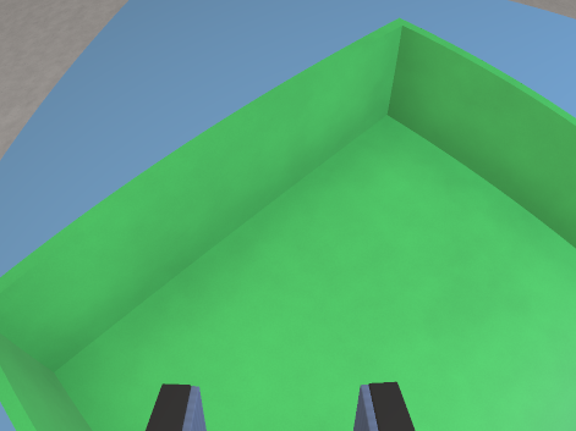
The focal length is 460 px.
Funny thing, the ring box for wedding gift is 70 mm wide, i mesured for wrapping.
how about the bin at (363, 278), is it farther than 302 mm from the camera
no
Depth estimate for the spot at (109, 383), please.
roughly 209 mm
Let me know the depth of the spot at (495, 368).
roughly 212 mm
